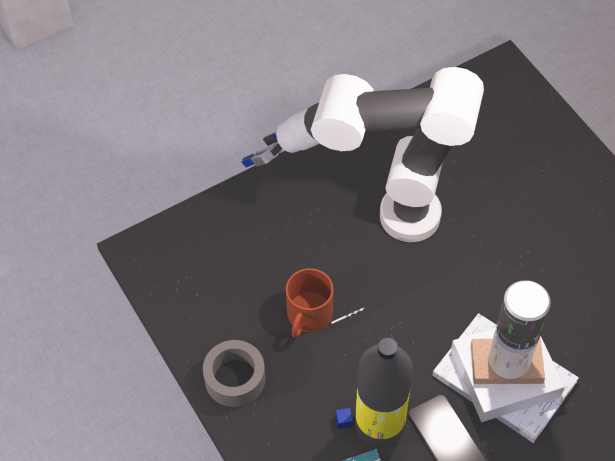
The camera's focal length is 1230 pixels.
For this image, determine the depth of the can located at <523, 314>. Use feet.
6.4ft
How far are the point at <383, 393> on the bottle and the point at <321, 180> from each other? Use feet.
2ft
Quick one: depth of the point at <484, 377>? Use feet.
7ft
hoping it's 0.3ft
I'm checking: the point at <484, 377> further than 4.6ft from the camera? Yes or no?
yes
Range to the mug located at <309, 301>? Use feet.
7.6ft
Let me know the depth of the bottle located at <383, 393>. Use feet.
6.5ft
